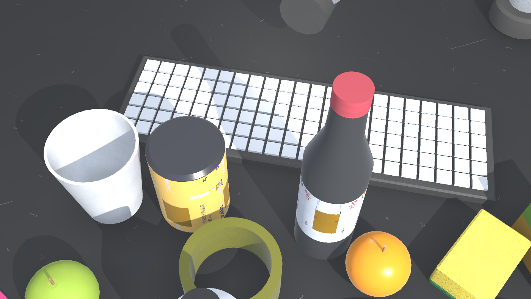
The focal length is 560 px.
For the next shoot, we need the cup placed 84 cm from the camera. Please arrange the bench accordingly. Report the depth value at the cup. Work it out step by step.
Real size: about 11.6 cm
Edges: (65, 118), (141, 202)
Apparent size = sqrt((141 - 65)^2 + (202 - 118)^2) = 113 px
Distance from the camera = focal length * real size / apparent size = 560 * 11.6 / 113 = 57.5 cm
